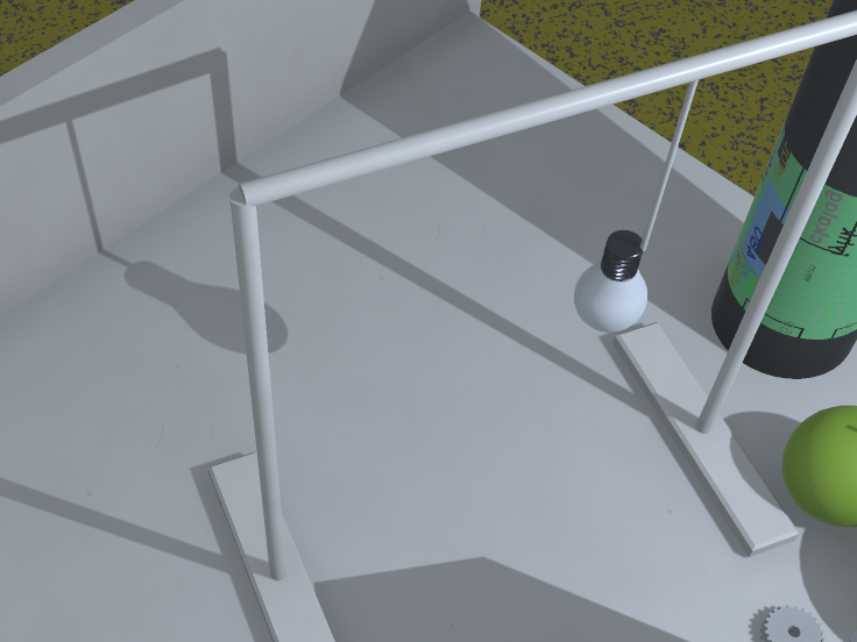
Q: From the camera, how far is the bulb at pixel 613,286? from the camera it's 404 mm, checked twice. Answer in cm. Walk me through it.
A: Distance = 40.4 cm (given)
So the depth is 40.4 cm.
